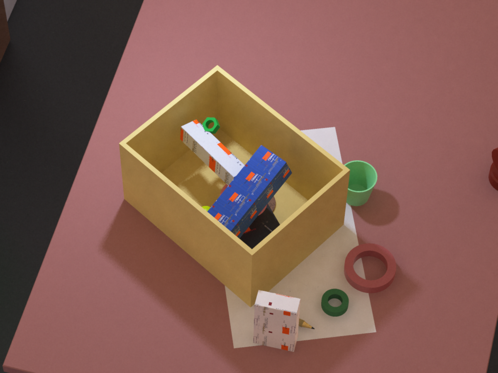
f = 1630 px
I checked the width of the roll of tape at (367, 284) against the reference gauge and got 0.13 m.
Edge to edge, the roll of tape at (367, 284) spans 0.13 m.
